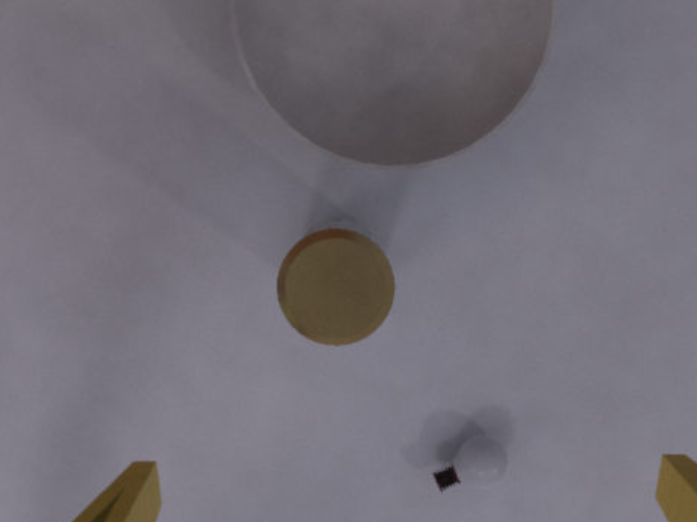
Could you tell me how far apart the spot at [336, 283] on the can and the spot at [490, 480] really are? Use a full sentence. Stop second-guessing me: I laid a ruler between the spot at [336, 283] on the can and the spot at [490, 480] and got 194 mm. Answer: Between the spot at [336, 283] on the can and the spot at [490, 480], the distance is 194 mm.
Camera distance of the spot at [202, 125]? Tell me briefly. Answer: The depth of the spot at [202, 125] is 426 mm.
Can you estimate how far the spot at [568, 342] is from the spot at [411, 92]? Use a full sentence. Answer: Measured in 3D, the distance from the spot at [411, 92] to the spot at [568, 342] is 189 mm.
